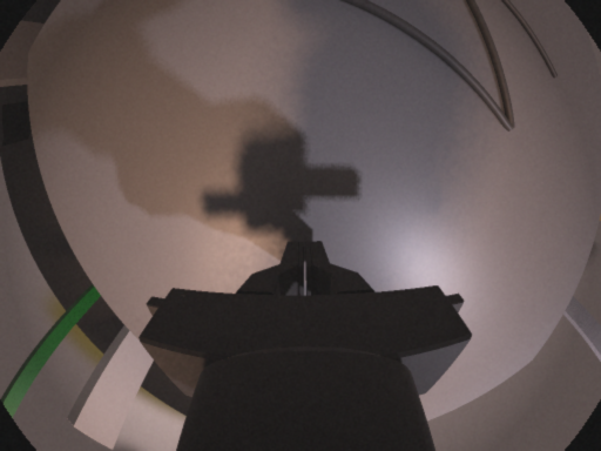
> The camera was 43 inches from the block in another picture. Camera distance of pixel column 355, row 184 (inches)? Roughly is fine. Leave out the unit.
4
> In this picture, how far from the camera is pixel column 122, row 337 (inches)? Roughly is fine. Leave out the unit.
44
